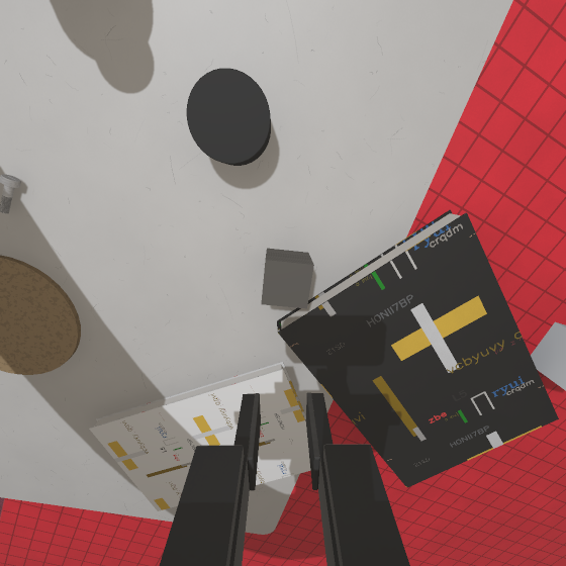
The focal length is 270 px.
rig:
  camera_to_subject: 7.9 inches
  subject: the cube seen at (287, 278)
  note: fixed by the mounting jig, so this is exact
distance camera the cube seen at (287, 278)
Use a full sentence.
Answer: Measured from the camera, the cube seen at (287, 278) is 7.9 inches away.
